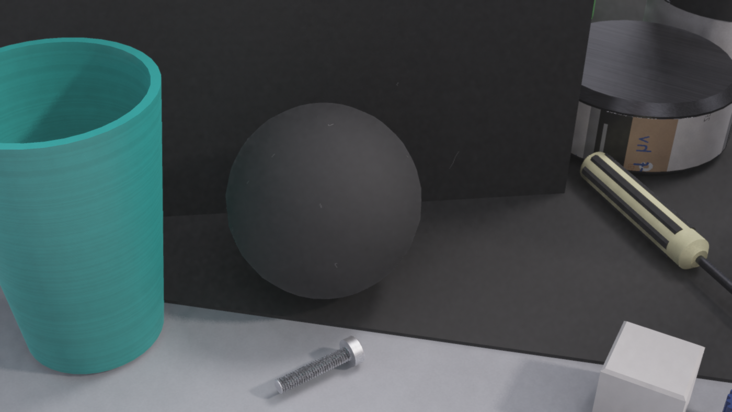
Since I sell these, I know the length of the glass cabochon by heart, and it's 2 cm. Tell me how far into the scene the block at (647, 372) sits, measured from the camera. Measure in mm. 280
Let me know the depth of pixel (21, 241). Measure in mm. 271
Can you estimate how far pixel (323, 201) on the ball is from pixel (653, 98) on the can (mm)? 161
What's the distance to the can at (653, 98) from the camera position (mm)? 386
